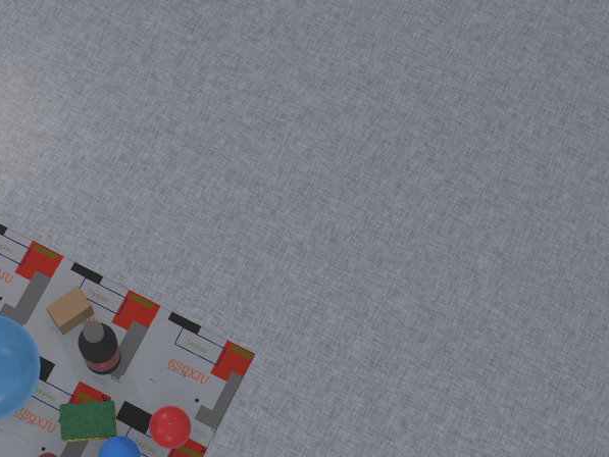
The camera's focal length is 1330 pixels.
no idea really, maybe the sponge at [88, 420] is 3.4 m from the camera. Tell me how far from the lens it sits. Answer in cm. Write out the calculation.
Actual size ≈ 9.0 cm
Endpoints: (60, 423), (116, 419)
Apparent size = √((116 - 60)² + (423 - 419)²) = 56 px
Depth = focal length × actual size / apparent size = 1330 × 9.0 / 56 = 213.8 cm
